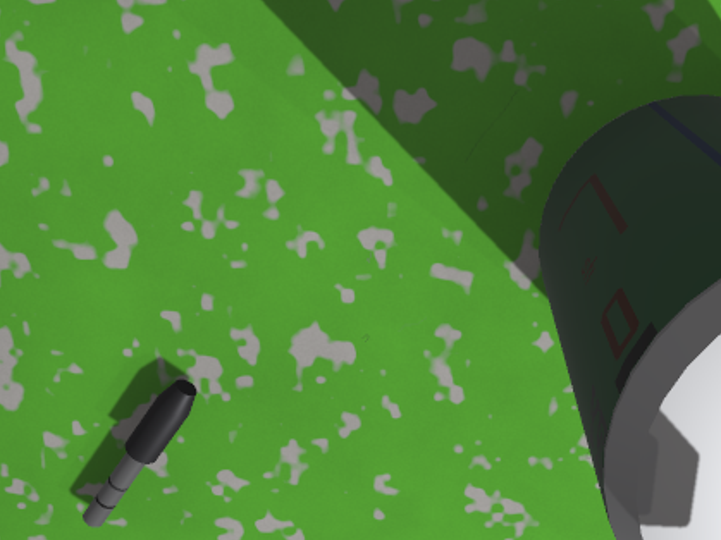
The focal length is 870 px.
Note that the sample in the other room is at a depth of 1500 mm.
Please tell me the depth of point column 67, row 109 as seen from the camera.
225 mm.

